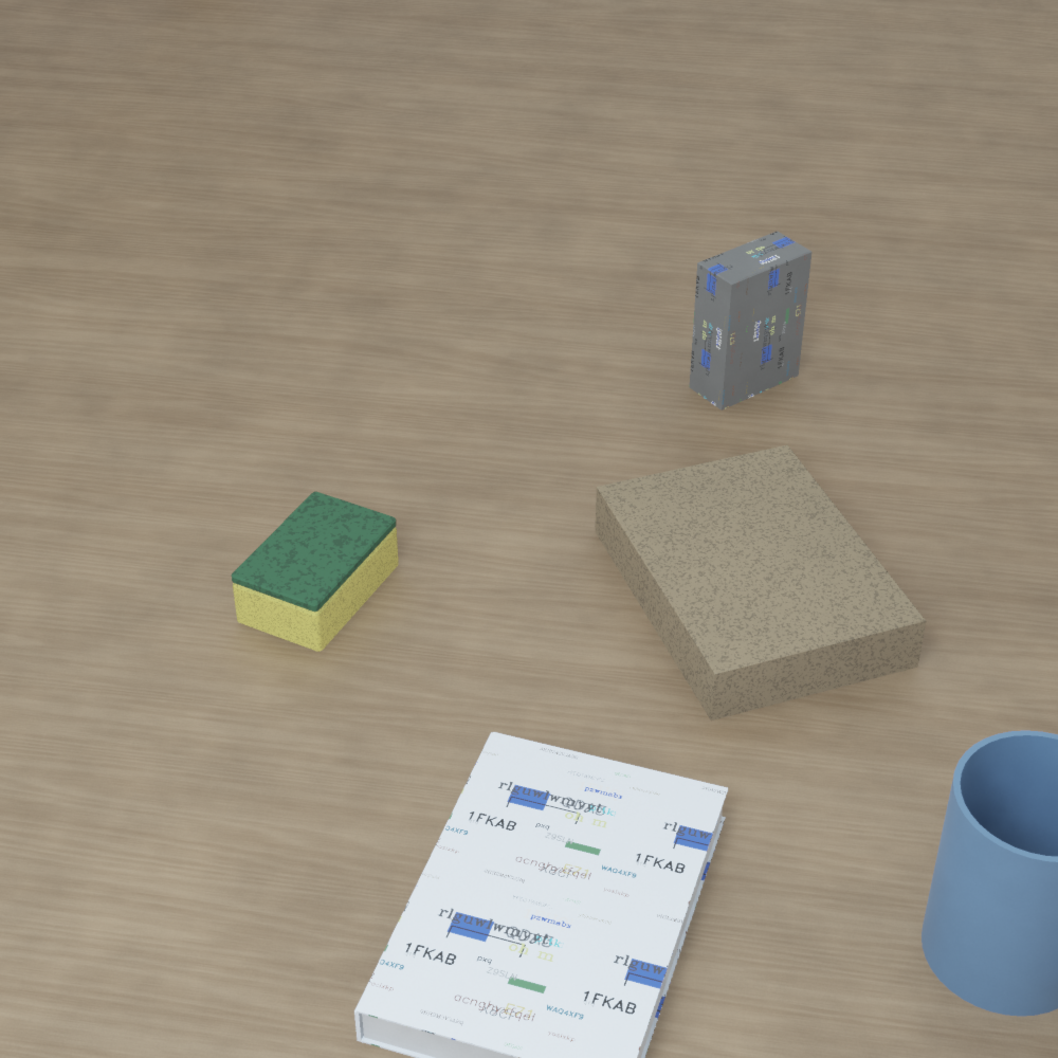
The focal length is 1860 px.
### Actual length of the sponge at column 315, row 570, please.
close to 93 mm

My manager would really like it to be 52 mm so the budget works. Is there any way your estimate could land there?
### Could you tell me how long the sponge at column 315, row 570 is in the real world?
Around 93 mm long.

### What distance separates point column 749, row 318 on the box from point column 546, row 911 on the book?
Estimated: 457 mm.

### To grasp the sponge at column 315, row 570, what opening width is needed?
I'd estimate 63 mm.

